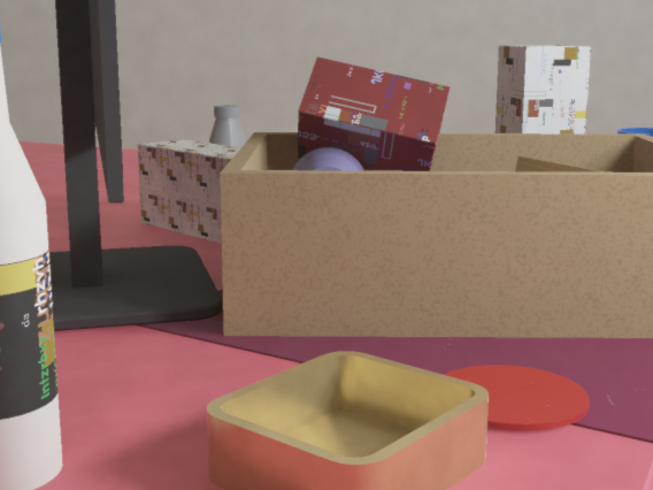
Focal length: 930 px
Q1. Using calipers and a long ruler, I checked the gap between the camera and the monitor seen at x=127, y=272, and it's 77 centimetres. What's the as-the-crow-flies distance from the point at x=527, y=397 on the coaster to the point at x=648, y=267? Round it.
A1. 16 centimetres

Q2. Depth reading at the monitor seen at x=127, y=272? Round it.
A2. 77 centimetres

